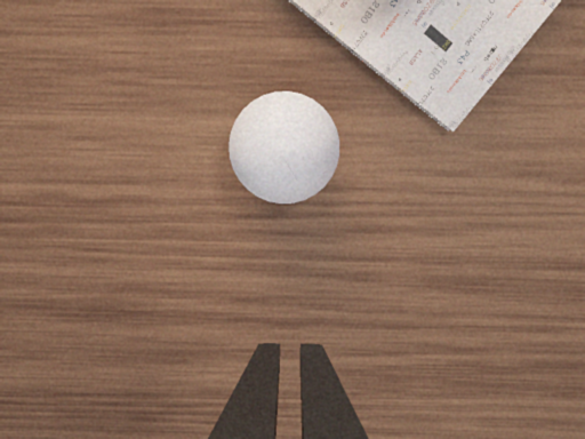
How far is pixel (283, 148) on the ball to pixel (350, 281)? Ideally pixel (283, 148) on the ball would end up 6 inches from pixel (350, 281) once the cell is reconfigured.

Looks like 5 inches.

